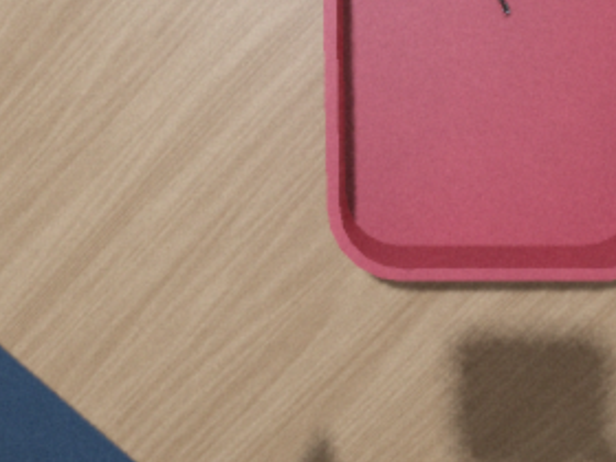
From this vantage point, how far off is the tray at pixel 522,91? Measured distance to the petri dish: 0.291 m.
0.34 m
